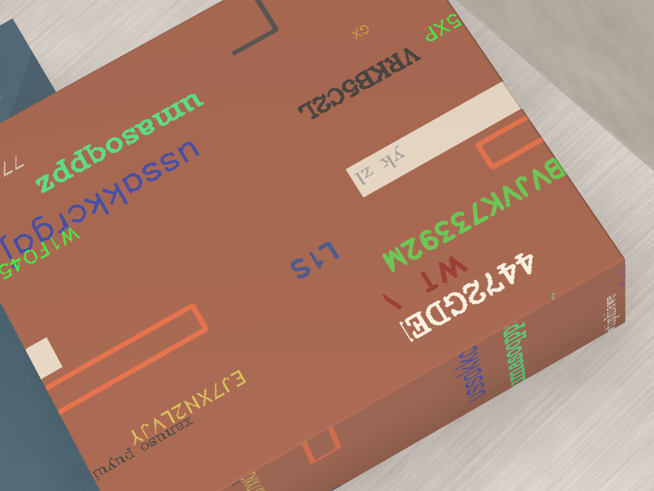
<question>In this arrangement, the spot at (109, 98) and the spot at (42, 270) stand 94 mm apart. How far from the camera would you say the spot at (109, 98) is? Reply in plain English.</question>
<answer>1063 mm from the camera.</answer>
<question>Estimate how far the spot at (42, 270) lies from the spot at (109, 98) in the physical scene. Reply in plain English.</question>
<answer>The stated value is 94 mm.</answer>
